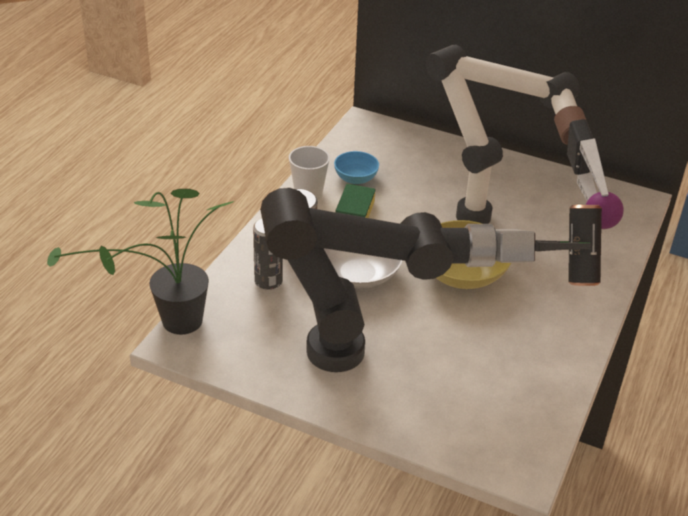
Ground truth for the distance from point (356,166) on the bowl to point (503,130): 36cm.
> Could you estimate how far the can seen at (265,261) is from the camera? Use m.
1.92m
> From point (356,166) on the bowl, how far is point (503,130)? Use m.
0.36m
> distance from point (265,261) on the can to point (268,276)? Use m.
0.04m
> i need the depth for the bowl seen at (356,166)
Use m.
2.27m
